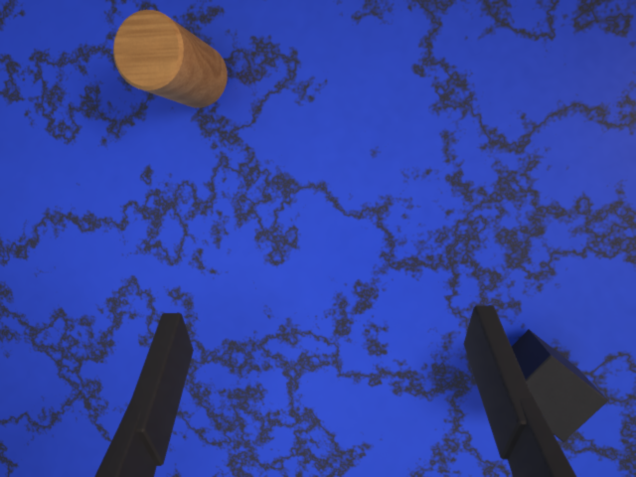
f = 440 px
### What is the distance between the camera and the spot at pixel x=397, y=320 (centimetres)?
Around 23.2 cm

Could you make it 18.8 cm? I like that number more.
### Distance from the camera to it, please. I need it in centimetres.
Around 23.2 cm

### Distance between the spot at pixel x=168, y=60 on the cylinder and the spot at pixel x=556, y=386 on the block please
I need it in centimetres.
Around 21.5 cm

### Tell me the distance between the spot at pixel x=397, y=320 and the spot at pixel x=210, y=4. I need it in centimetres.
Around 19.2 cm

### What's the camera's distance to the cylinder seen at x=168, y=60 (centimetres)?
Around 18.5 cm

